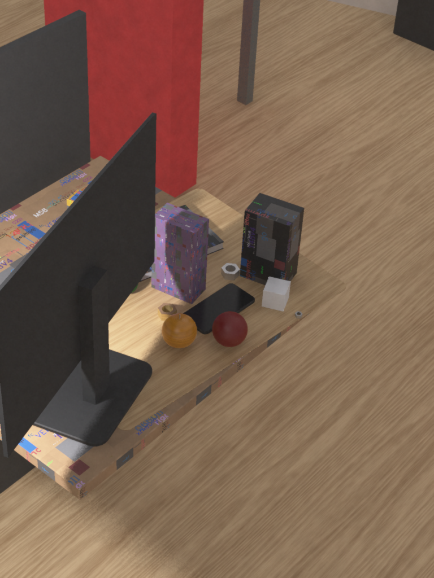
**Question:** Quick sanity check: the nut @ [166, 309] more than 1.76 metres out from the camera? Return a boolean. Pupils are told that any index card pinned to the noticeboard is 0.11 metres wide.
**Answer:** true

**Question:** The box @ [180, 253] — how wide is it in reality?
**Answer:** 0.1 metres

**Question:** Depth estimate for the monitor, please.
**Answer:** 1.97 metres

